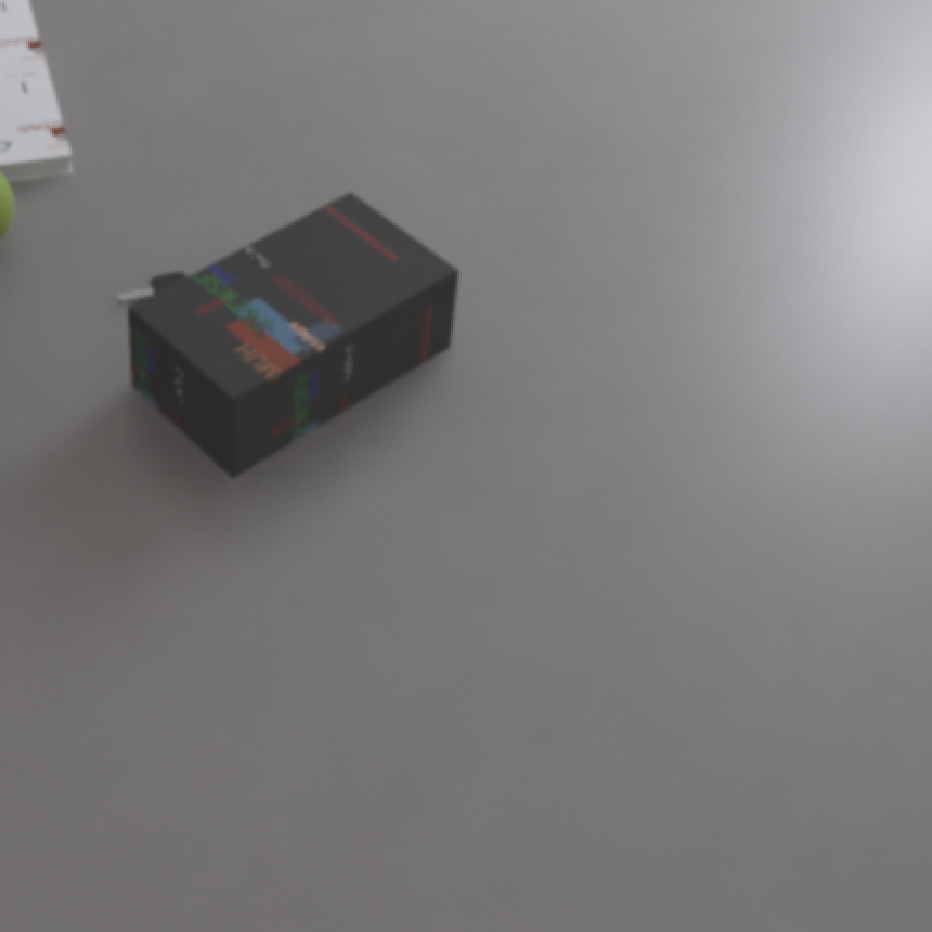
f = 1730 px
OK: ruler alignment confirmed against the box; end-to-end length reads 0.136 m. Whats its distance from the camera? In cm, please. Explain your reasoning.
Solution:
True span = 13.6 cm, as given
Edge pixels: (156, 407), (423, 246)
Apparent span = √((423 - 156)² + (407 - 246)²) = 312 px
Distance = focal length × true span / apparent span = 1730 × 13.6 / 312 = 75.4 cm
